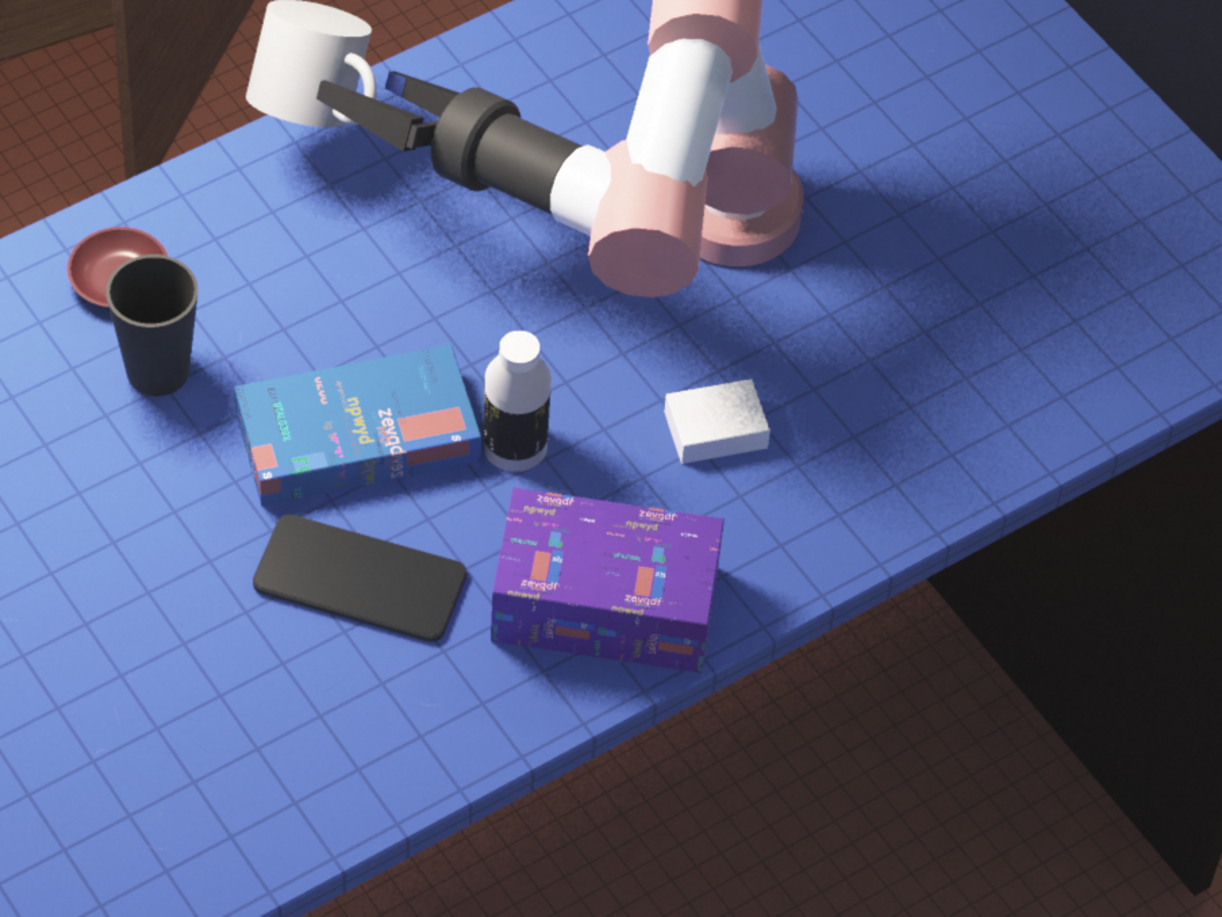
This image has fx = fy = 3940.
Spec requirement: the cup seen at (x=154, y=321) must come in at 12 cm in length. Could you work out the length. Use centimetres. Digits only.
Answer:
11
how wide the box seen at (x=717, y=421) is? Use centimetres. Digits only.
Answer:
7
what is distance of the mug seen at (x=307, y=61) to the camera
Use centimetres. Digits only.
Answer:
314
